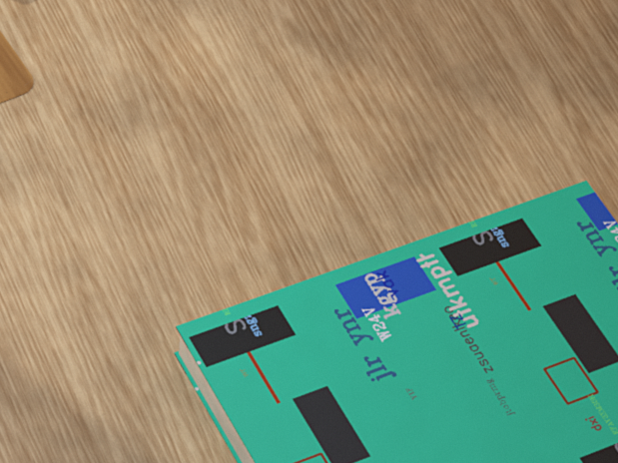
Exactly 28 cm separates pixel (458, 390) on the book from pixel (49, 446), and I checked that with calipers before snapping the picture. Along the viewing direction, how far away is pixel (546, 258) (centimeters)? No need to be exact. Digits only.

191

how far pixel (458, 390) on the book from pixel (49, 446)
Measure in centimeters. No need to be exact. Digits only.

28

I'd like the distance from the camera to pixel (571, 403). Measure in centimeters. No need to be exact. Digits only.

184

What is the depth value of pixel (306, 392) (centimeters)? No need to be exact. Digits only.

183

